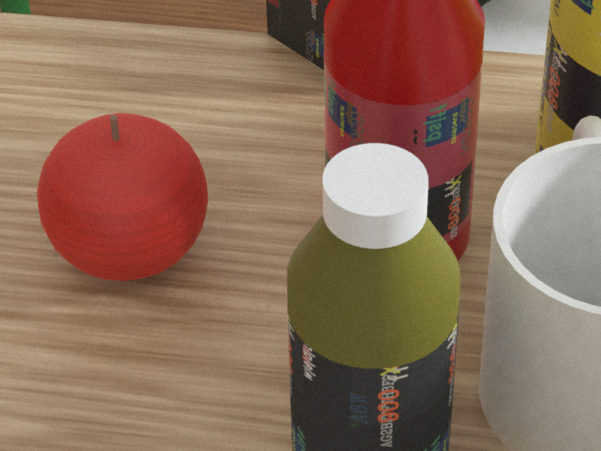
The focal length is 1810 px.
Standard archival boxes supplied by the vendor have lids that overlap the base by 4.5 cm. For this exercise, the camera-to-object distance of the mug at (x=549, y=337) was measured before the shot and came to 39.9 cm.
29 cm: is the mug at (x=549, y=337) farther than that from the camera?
Yes.
